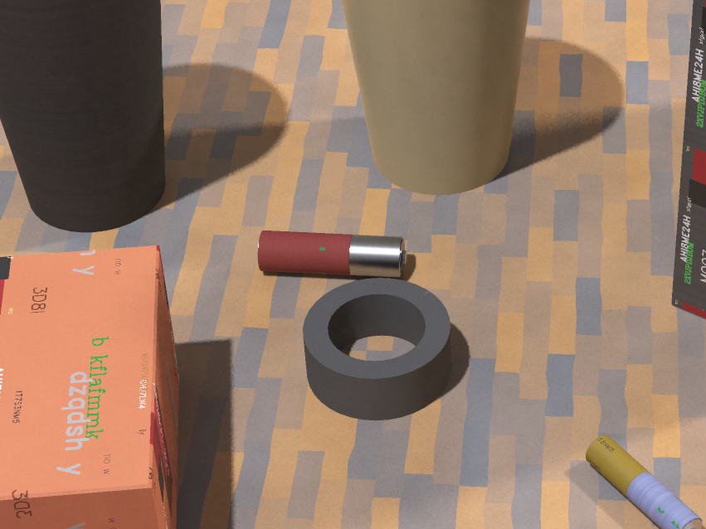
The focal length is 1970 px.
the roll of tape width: 0.047 meters
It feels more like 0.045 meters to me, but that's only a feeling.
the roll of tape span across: 0.047 meters
